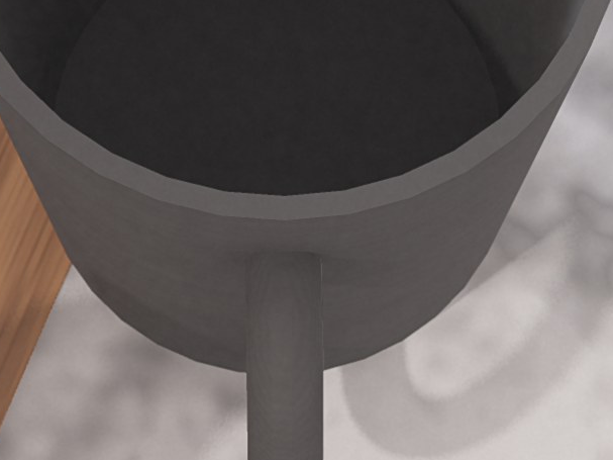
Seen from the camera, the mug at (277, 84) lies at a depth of 0.324 metres.
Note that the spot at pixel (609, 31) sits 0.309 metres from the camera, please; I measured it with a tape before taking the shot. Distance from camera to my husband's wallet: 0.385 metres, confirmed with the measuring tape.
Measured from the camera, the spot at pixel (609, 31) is 0.309 metres away.
